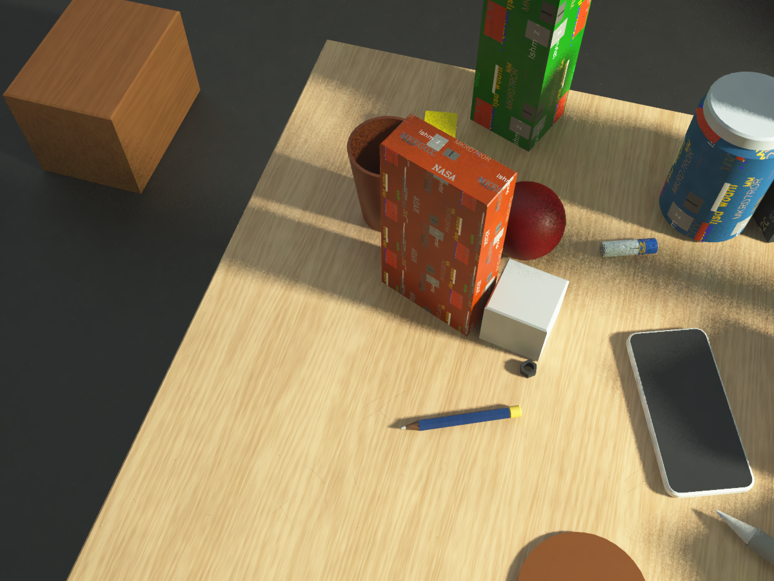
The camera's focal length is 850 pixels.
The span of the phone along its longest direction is 5.7 inches.
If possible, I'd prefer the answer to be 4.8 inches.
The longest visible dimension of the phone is 5.7 inches.
